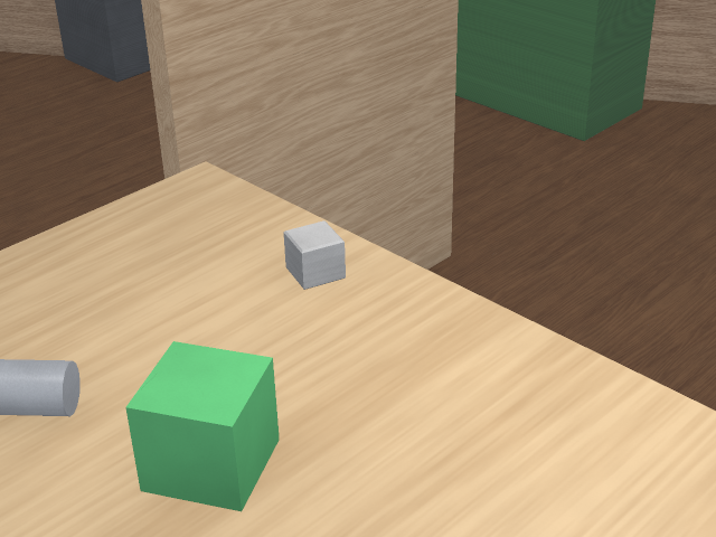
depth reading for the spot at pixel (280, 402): 0.54 m
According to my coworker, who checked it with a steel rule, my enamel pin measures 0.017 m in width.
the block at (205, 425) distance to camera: 0.46 m
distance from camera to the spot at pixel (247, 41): 1.53 m
